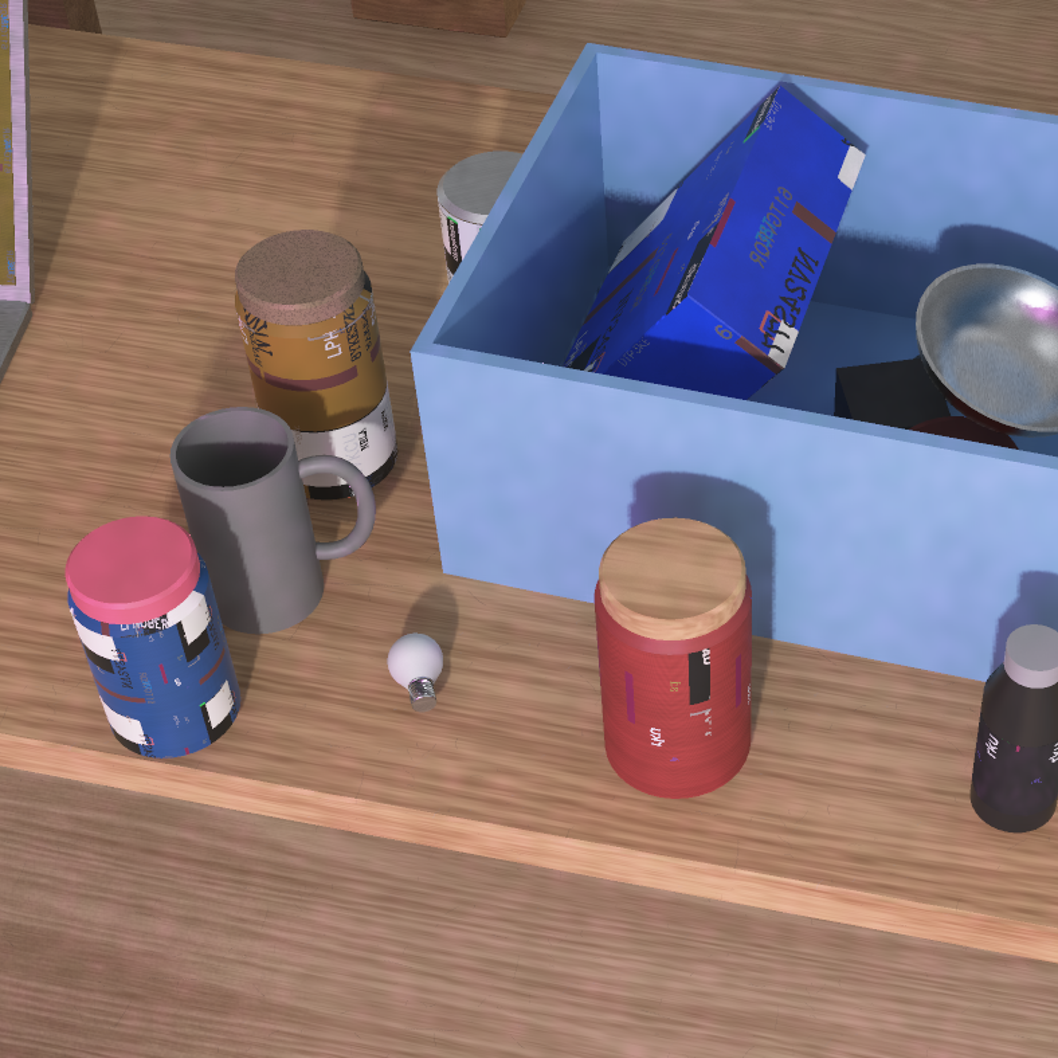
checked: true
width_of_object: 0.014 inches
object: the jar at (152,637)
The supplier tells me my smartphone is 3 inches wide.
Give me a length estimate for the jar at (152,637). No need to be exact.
5 inches
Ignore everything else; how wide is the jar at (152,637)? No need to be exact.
That 0.014 inches doesn't fit this picture. I'd estimate 3 inches.
